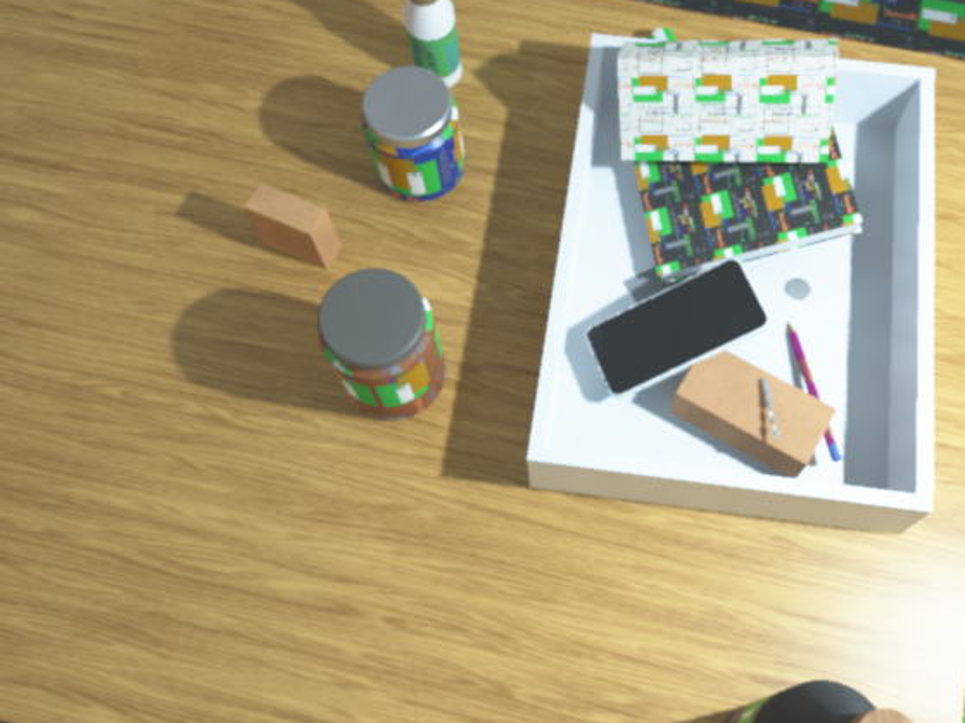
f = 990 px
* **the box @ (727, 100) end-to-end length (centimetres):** 17
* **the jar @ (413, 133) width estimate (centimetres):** 8
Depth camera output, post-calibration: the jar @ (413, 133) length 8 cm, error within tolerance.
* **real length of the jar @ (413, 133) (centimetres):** 8
